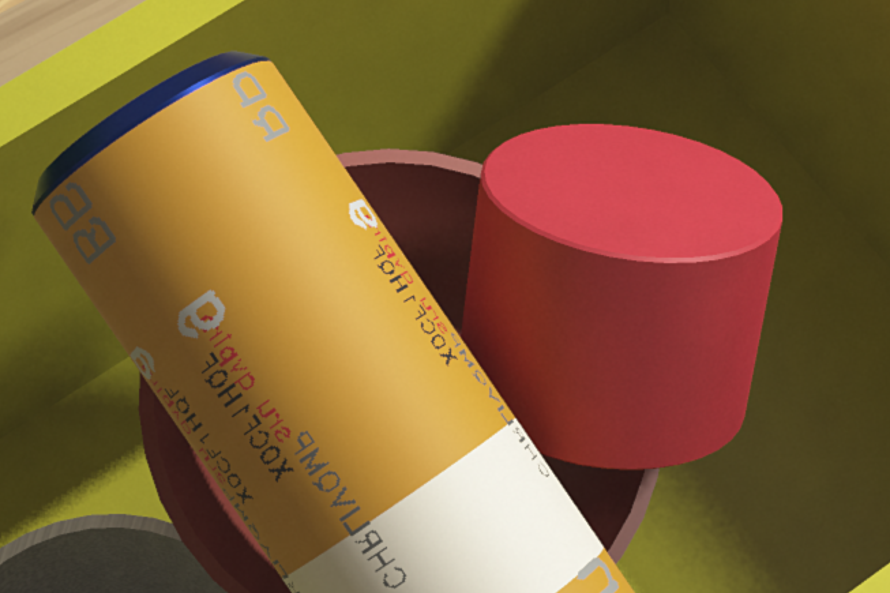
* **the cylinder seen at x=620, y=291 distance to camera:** 0.447 m.
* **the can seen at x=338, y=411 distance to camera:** 0.429 m.
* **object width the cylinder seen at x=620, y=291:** 0.057 m.
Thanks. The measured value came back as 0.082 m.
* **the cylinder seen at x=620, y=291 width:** 0.082 m.
